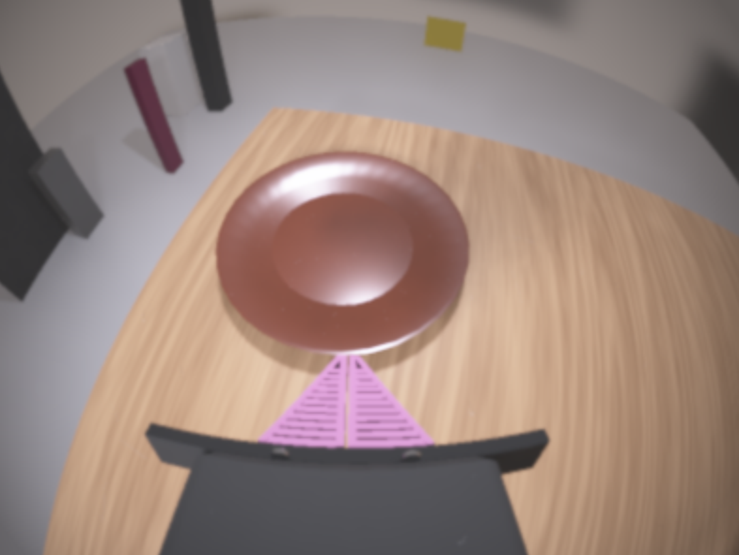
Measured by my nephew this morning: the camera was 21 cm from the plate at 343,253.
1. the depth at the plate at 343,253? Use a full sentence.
Along the camera's viewing axis, the plate at 343,253 is 21 cm out.
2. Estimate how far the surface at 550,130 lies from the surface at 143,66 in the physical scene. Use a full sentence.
The vector from the surface at 143,66 to the surface at 550,130 has a length of 191.2 cm.
